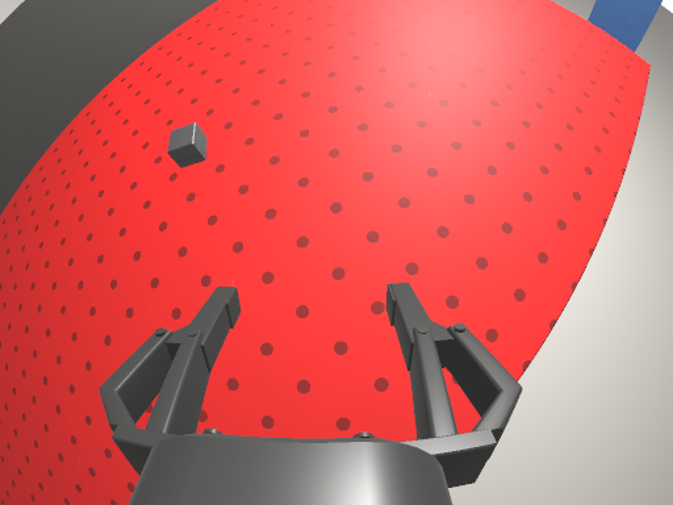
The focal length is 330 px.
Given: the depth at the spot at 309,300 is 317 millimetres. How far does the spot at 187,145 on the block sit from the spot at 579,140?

I get 512 millimetres.

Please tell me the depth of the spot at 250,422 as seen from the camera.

282 millimetres from the camera.

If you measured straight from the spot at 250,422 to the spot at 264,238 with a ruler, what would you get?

I get 191 millimetres.

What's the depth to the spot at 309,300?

It's 317 millimetres away.

